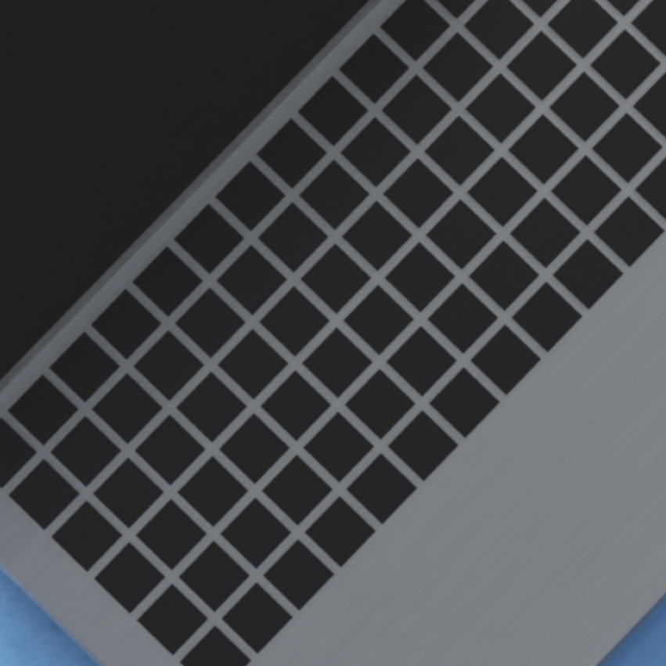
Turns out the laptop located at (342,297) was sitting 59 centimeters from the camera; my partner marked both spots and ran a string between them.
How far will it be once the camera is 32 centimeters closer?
27 centimeters.

